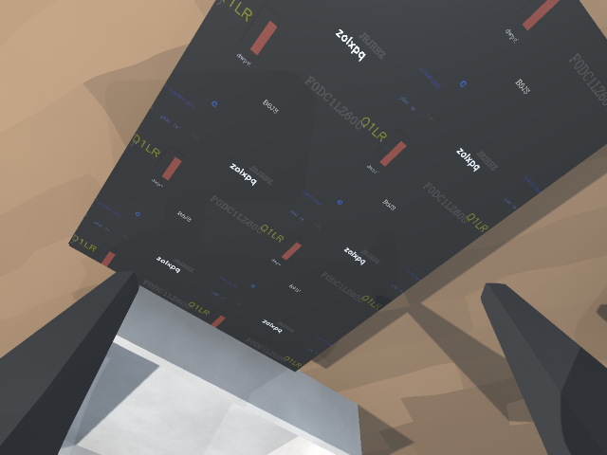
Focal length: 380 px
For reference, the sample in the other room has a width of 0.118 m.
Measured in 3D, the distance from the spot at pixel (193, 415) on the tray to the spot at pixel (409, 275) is 0.214 m.
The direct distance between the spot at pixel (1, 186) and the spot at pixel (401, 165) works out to 0.2 m.
